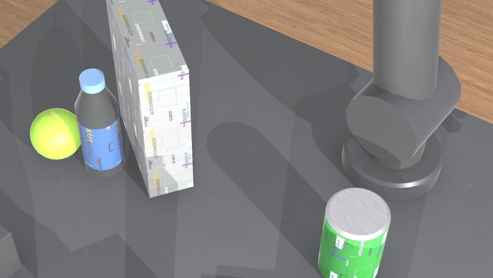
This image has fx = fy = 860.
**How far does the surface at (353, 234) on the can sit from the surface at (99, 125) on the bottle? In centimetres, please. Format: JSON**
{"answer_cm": 34.1}

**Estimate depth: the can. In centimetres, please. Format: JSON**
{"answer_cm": 95.4}

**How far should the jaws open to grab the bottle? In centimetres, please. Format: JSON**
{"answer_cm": 5.1}

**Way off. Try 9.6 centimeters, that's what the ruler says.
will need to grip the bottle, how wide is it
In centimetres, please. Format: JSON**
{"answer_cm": 9.6}

